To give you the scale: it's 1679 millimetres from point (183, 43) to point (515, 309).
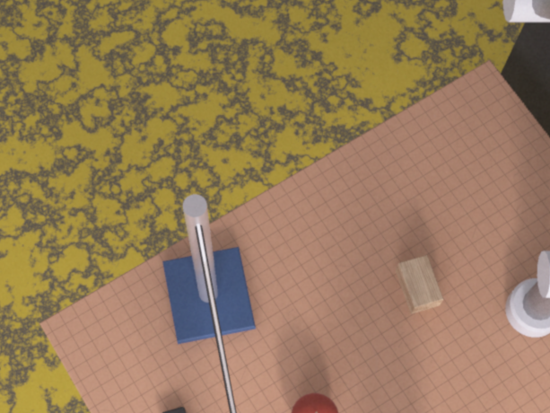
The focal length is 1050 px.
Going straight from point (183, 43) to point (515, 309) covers 1679 millimetres.
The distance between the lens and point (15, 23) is 3098 millimetres.
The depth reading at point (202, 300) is 1694 millimetres.
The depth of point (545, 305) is 1597 millimetres.
